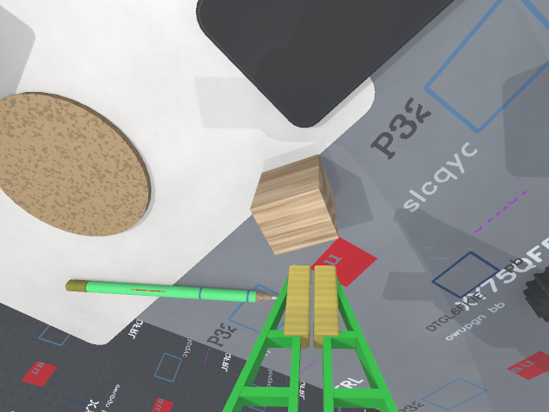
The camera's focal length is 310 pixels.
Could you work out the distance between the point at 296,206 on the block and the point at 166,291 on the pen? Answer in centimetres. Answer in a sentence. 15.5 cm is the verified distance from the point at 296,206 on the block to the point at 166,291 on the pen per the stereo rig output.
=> The vector from the point at 296,206 on the block to the point at 166,291 on the pen has a length of 15.5 cm.
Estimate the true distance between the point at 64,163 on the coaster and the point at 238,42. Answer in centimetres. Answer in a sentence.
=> The 3D distance between the point at 64,163 on the coaster and the point at 238,42 comes to 13.5 cm.
